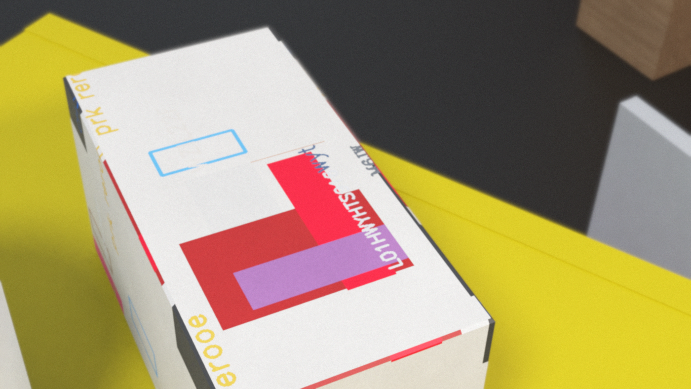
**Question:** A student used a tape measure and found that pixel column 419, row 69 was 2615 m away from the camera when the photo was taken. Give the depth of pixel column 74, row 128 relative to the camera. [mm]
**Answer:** Roughly 304 millimeters from the viewpoint.

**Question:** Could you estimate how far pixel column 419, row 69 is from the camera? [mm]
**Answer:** 2615 m can't be right. It looks like about 2615 millimeters.

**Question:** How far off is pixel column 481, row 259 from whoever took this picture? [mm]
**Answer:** I'd estimate 344 millimeters.

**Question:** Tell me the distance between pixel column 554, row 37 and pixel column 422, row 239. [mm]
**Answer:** About 2568 millimeters, straight-line.

